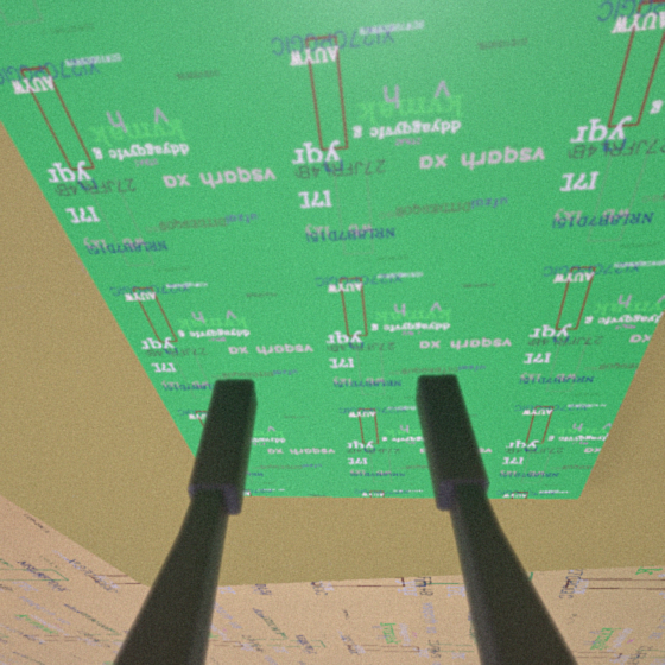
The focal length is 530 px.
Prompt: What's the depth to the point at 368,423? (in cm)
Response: Approximately 20.1 centimetres

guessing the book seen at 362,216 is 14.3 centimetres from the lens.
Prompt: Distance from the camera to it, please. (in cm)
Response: Approximately 13.5 centimetres

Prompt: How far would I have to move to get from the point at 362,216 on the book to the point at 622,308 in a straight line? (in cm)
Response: Approximately 8 centimetres

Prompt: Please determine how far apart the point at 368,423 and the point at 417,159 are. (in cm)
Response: Approximately 10.8 centimetres

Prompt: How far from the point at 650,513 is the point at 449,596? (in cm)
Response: Approximately 15.9 centimetres

